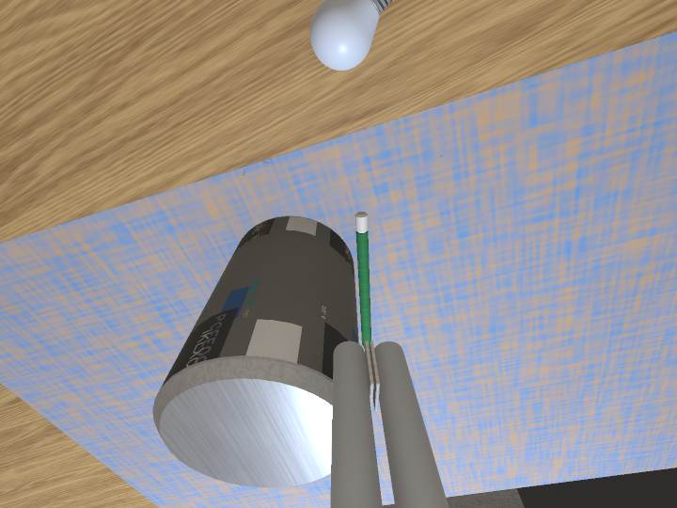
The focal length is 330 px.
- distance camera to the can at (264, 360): 3.9 inches
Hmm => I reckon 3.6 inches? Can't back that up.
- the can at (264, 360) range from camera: 3.9 inches
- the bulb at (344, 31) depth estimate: 4.8 inches
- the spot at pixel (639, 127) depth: 6.4 inches
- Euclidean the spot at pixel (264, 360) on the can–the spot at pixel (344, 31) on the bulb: 4.7 inches
